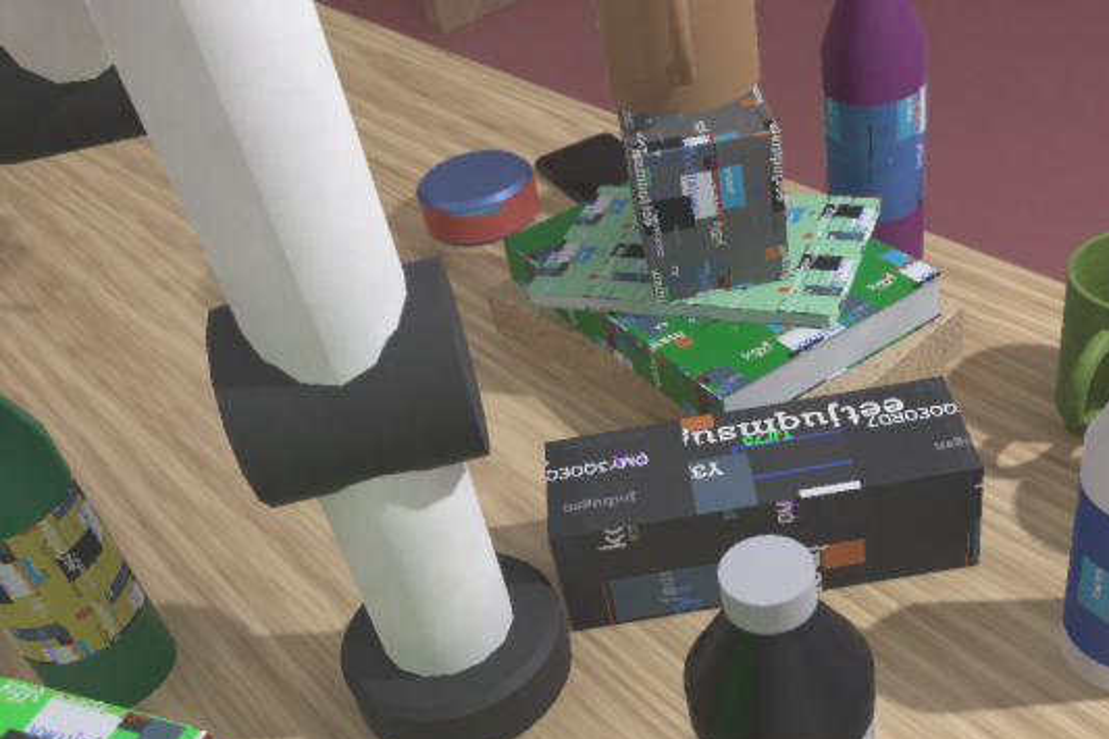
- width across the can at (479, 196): 8.2 cm
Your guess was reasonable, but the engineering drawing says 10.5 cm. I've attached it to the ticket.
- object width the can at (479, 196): 10.5 cm
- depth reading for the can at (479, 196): 109.1 cm
